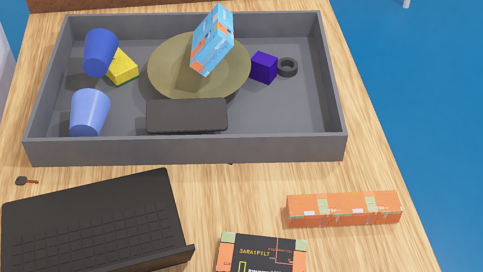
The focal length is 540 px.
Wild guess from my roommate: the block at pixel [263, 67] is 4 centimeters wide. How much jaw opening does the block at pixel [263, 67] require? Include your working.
Distance ≈ 117.7 cm
Edge pixels: (251, 63), (276, 72)
Size in the image = sqrt((276 - 251)^2 + (72 - 63)^2) = 27 px
Actual size = distance * size in the image / focal length = 117.7 * 27 / 540 = 5.9 cm
